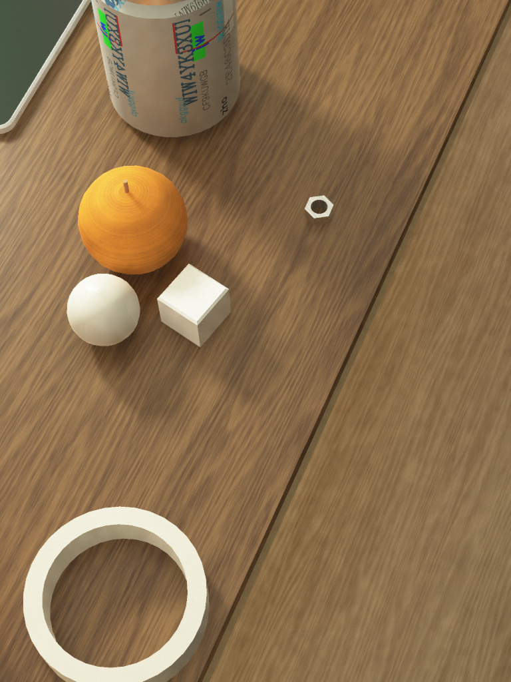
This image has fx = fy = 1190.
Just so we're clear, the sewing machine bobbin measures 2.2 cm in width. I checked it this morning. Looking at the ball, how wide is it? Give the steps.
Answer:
Depth ~ 69.2 cm
Endpoints: (67, 310), (139, 310)
Apparent span = 139 - 67 = 72 px
Real span = depth * apparent span / focal length = 69.2 * 72 / 1190 = 4.2 cm
